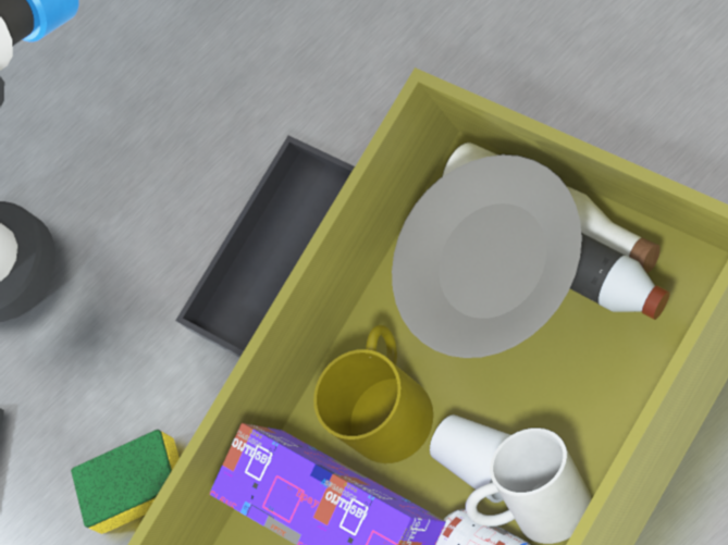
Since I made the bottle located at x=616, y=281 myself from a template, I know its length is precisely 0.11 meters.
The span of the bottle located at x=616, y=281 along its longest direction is 0.11 meters.
